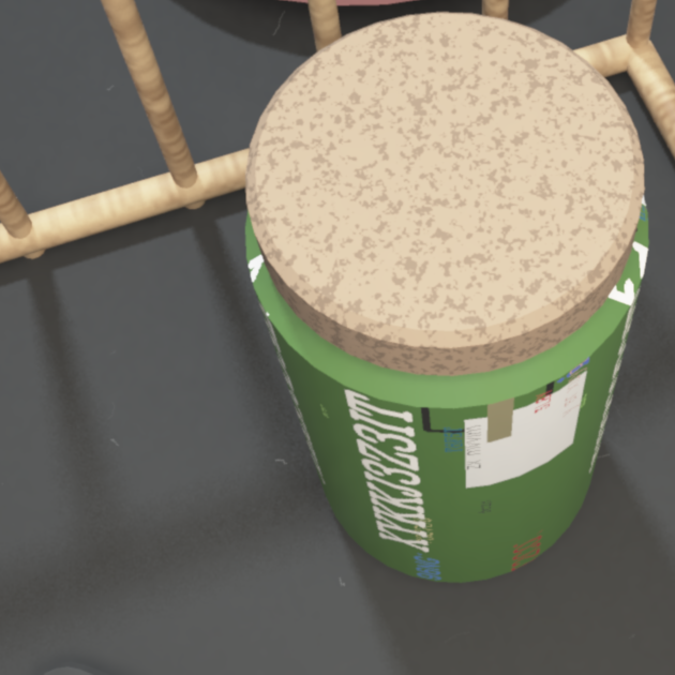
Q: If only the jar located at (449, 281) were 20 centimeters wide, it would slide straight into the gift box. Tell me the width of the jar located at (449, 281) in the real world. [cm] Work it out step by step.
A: Depth ≈ 21.7 cm
Endpoints: (257, 297), (636, 297)
Apparent size = 636 - 257 = 379 px
Focal length ≈ 1220 px
Real size = depth × apparent size / focal length = 21.7 × 379 / 1220 = 6.7 cm
